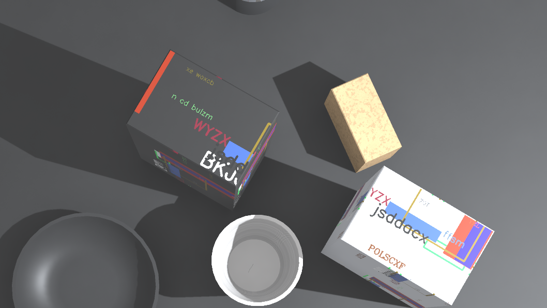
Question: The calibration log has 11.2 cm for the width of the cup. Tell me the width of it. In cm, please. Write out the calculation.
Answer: Actual size: about 11.2 cm, as given
There's nothing to calculate: the width is 11.2 cm.
